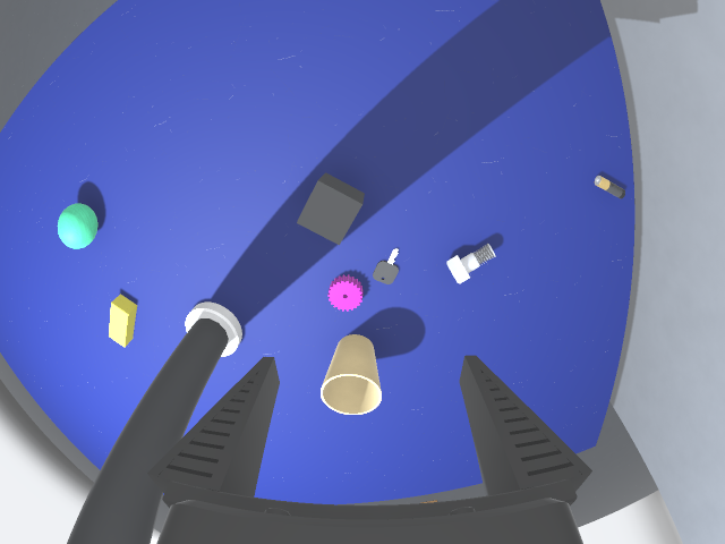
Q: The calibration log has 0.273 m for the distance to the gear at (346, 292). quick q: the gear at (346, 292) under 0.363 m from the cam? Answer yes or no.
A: yes
